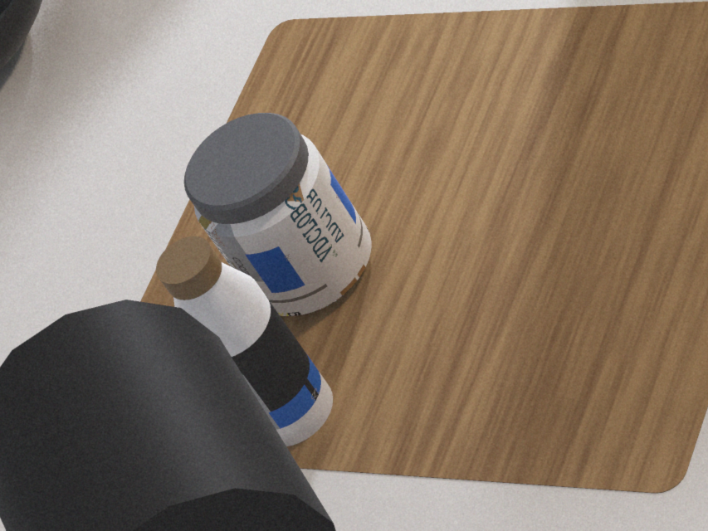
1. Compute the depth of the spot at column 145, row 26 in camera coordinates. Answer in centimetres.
159.7
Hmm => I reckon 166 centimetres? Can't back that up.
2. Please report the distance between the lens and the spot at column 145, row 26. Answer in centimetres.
159.7
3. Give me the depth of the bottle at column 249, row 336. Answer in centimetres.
125.6
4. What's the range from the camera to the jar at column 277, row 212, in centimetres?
131.2
